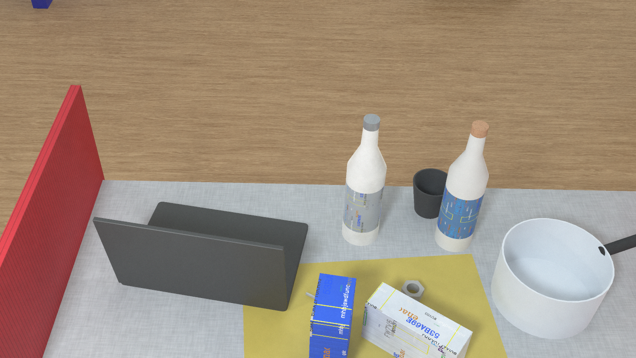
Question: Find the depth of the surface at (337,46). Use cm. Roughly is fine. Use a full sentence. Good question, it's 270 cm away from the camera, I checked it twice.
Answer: The distance from the camera to the surface at (337,46) is 270 cm.

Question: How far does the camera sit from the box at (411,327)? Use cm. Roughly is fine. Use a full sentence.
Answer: The z-distance from the camera to the box at (411,327) is 99 cm.

